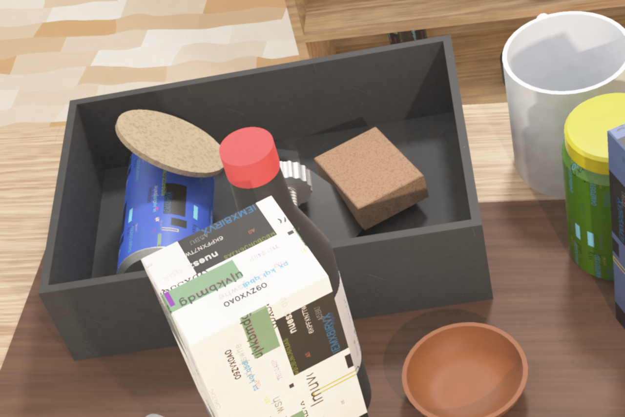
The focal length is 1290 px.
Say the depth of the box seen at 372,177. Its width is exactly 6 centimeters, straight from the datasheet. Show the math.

Actual size ~ 6.0 cm (your figure)
Edge pixels: (340, 193), (407, 158)
Size in the image = sqrt((407 - 340)**2 + (193 - 158)**2) = 76 px
Depth = focal length * actual size / size in the image = 1290 * 6.0 / 76 = 101.8 cm
